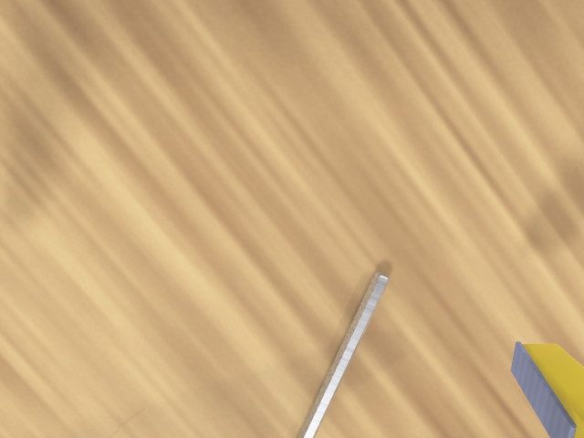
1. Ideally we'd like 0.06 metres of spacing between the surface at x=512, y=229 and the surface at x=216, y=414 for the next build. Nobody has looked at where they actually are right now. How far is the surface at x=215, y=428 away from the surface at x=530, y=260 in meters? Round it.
They're about 0.07 metres apart.
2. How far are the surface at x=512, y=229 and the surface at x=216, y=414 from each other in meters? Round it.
Looks like 0.07 metres.
